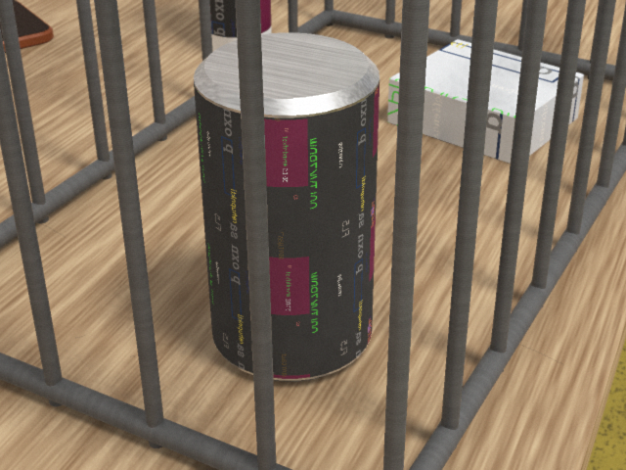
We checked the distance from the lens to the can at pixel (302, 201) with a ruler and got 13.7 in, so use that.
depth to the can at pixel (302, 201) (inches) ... 13.7
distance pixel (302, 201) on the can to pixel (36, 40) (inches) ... 15
